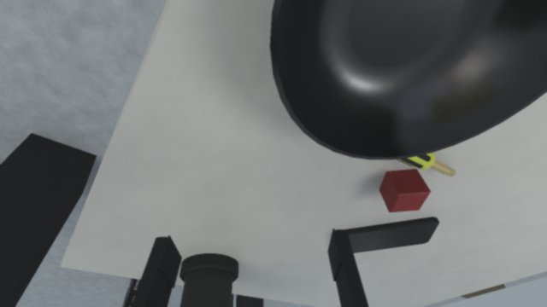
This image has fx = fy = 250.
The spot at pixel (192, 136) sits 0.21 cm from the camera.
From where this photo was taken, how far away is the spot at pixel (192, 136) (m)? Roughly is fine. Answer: 0.21 cm can't be right. It looks like about 0.21 meters.
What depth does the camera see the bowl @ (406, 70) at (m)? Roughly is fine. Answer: 0.17 meters
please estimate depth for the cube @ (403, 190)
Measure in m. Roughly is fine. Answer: 0.24 meters
